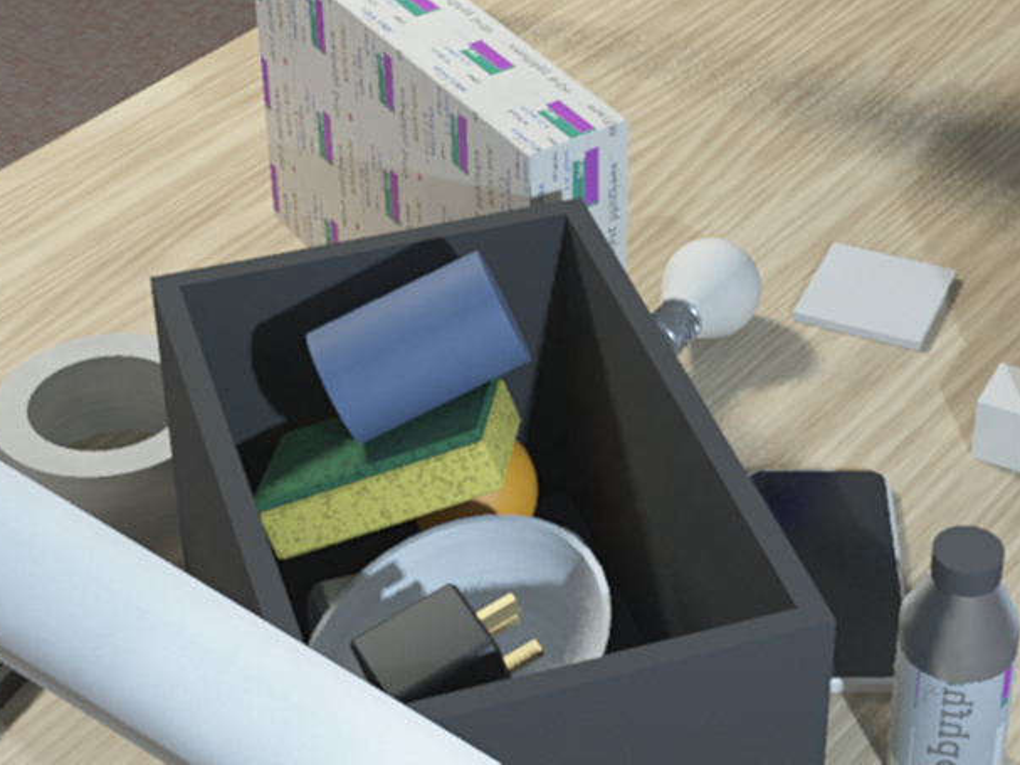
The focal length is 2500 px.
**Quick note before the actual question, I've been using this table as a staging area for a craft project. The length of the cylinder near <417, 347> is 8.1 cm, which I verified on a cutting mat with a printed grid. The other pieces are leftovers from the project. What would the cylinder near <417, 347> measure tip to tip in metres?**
It's 0.081 m, as stated.

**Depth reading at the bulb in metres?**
That's 1.276 m.

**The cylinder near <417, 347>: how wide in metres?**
0.051 m

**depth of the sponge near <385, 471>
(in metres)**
It's 1.029 m away.

